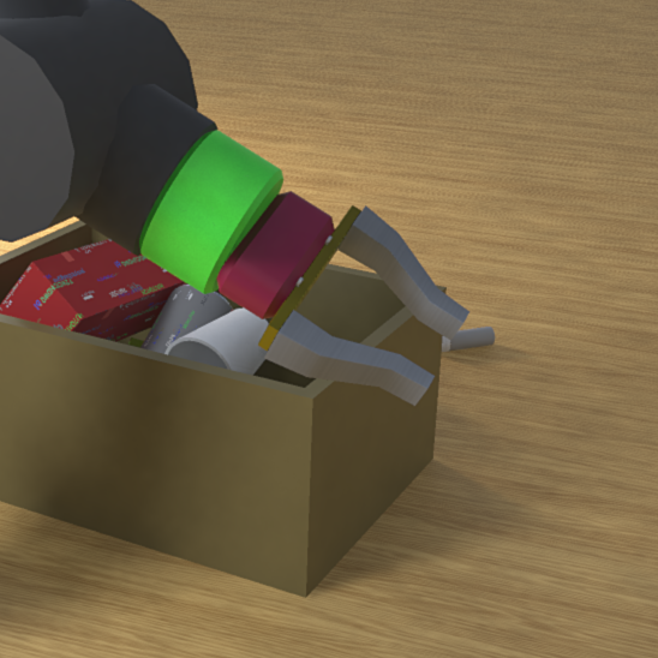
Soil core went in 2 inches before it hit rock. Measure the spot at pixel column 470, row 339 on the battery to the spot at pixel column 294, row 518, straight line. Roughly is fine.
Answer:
20 inches
